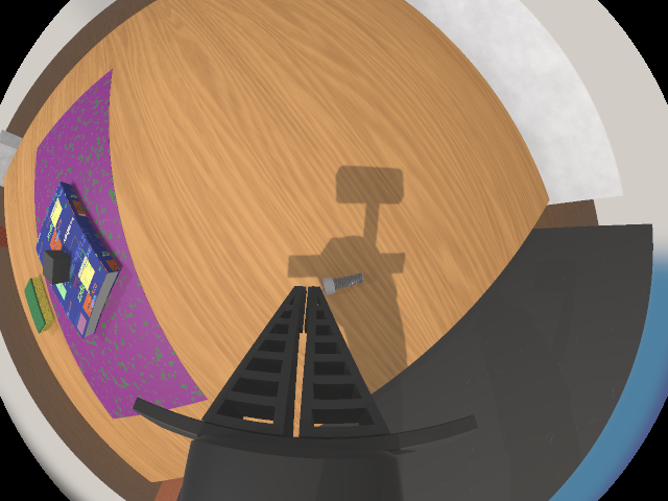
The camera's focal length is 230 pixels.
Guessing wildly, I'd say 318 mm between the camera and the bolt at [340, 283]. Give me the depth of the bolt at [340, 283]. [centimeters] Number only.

24.4

